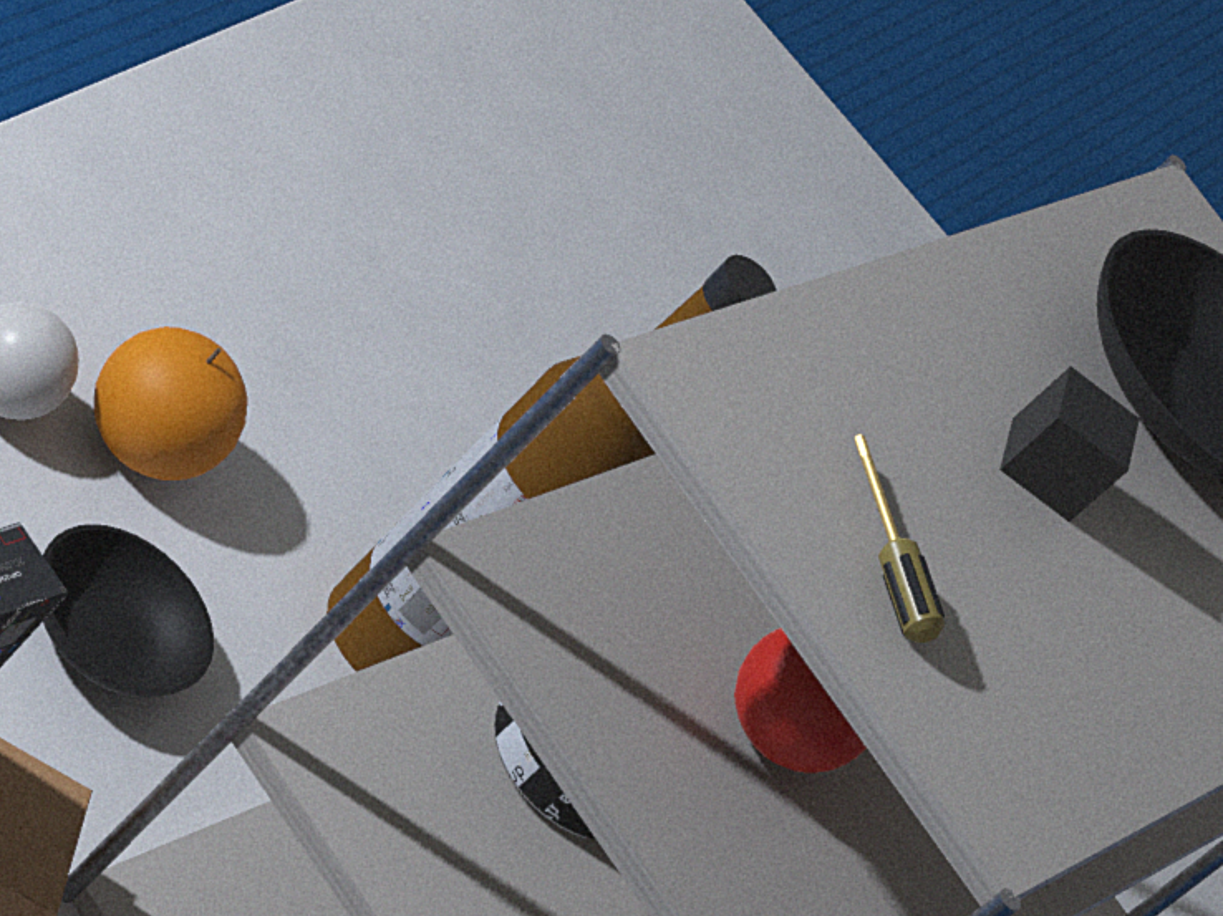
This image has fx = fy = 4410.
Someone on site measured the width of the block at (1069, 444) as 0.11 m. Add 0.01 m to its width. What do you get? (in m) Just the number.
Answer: 0.12
